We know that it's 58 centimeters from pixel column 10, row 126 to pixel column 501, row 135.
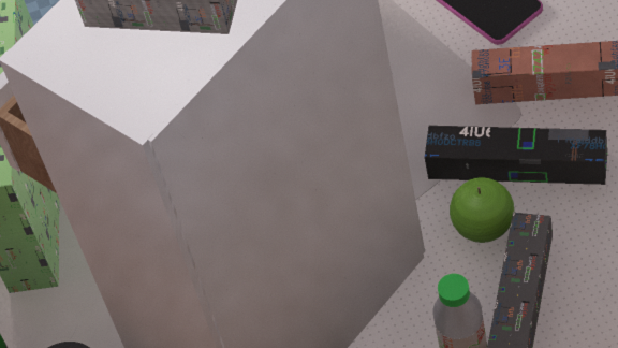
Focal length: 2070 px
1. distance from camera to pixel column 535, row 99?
About 233 centimeters.
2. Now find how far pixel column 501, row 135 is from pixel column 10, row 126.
58 centimeters.
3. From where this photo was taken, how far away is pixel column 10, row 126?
About 195 centimeters.
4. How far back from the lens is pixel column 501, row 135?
About 226 centimeters.
